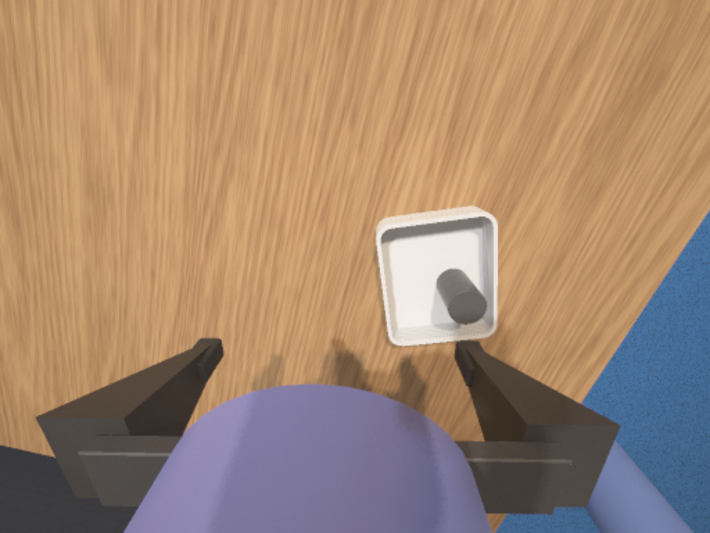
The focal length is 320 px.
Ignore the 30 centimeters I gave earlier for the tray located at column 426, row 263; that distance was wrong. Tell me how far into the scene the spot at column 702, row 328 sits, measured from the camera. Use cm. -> 125.9
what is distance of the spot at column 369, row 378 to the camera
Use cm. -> 31.1
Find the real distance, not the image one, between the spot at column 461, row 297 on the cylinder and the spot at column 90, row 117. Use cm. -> 30.7
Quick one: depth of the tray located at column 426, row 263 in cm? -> 26.4
